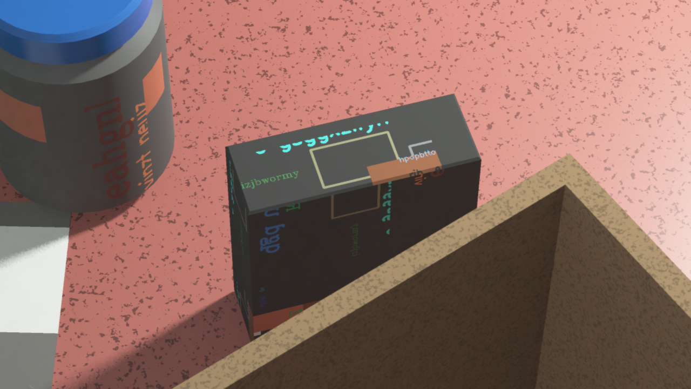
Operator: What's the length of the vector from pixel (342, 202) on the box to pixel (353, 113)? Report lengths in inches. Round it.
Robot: Around 5 inches.
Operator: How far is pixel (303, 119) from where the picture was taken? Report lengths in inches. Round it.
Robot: I'd estimate 32 inches.
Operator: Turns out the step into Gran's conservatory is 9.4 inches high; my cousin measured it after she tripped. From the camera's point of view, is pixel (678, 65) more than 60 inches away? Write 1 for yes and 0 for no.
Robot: 0
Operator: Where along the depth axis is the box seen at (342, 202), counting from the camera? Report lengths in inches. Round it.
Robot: About 28 inches.
